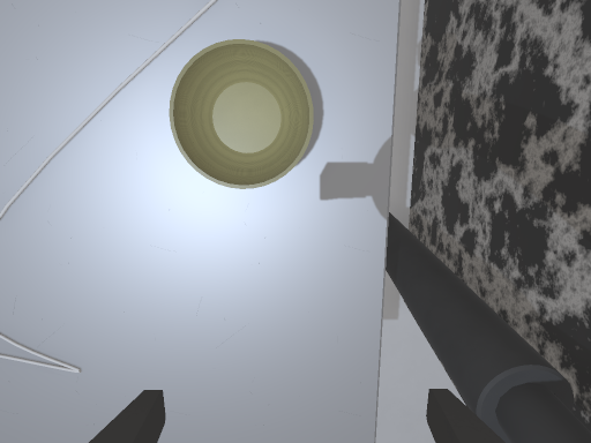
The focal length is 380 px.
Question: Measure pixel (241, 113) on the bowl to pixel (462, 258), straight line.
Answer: 523 mm

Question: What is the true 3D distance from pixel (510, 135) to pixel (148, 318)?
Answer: 507 mm

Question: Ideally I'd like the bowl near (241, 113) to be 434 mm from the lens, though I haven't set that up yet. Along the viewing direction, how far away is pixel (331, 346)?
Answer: 361 mm

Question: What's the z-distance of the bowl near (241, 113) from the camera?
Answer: 306 mm

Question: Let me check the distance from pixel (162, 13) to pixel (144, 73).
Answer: 47 mm

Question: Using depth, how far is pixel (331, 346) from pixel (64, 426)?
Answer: 285 mm

